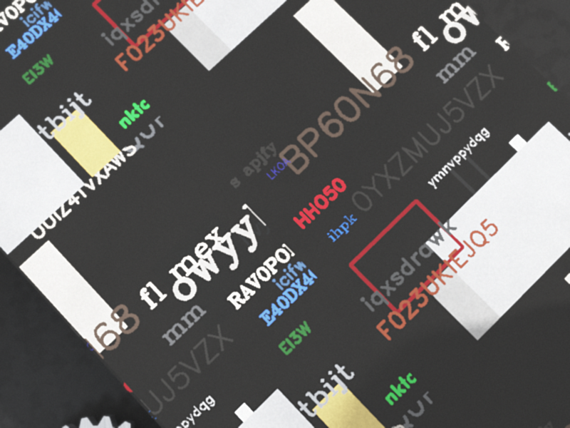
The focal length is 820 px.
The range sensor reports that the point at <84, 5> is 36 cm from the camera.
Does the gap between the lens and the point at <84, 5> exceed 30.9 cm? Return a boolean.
True
